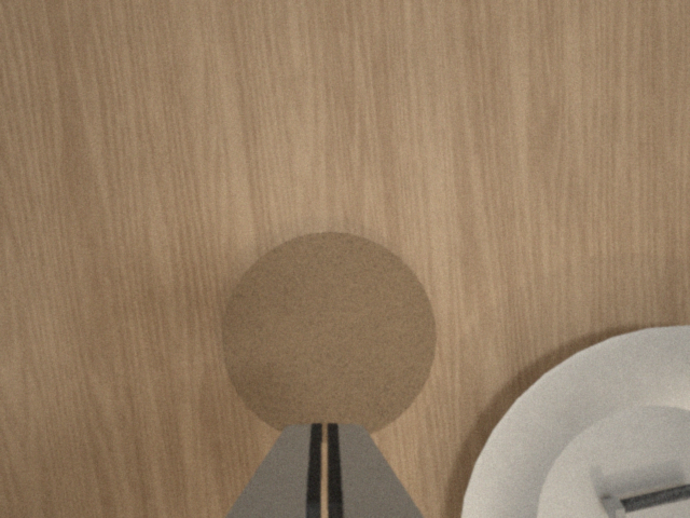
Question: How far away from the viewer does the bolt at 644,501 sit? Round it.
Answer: 0.21 m

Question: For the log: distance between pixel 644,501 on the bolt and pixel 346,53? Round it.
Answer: 0.24 m

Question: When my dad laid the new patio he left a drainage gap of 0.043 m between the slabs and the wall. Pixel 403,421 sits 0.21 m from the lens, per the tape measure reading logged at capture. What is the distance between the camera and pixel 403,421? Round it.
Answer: 0.21 m

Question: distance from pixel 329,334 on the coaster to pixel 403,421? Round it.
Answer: 0.05 m

